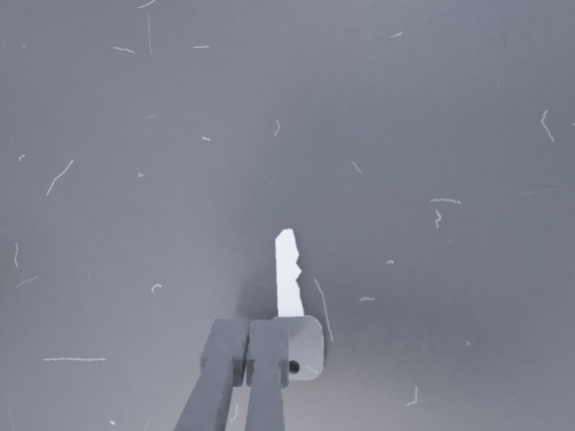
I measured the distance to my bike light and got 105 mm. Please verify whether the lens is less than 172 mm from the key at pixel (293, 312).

yes

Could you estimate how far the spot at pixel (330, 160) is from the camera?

about 122 mm

